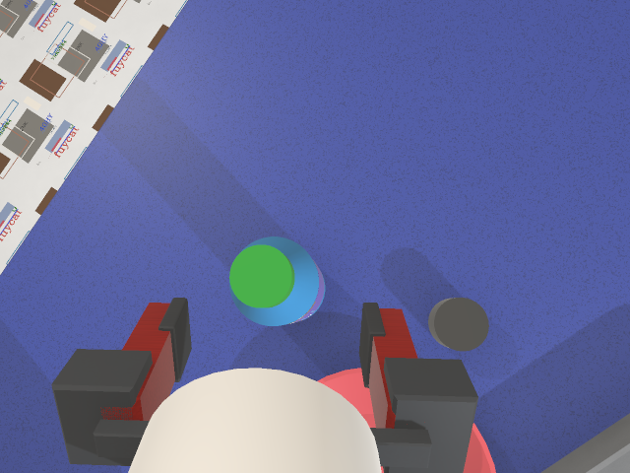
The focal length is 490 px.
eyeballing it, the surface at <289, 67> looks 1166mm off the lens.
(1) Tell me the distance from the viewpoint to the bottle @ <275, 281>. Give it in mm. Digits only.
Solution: 228
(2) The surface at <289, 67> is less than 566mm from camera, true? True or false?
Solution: True
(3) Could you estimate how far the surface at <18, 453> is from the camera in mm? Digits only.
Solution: 350
